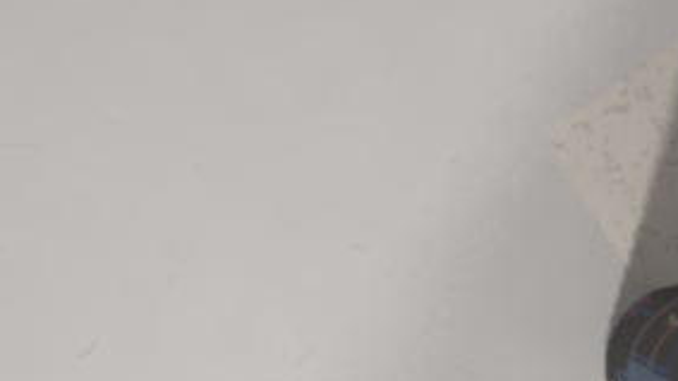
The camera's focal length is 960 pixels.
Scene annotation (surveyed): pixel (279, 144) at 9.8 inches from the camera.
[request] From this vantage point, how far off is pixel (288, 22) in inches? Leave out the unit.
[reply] 9.8
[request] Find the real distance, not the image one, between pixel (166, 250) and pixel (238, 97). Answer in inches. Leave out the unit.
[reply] 1.7
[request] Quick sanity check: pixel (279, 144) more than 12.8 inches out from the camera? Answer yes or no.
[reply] No.
